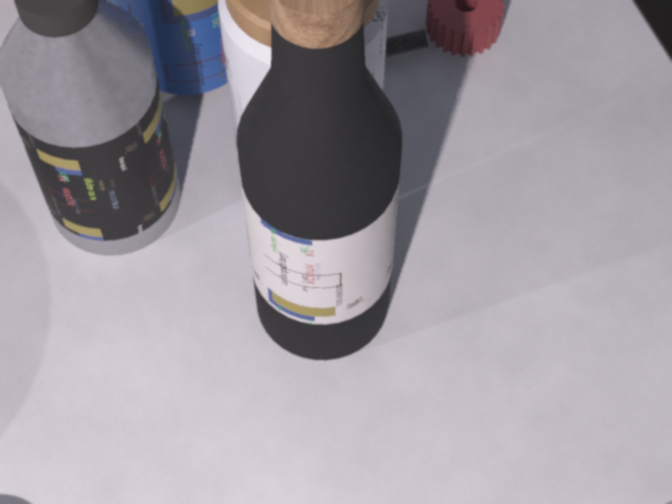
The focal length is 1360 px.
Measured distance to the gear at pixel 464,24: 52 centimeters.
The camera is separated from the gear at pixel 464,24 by 52 centimeters.
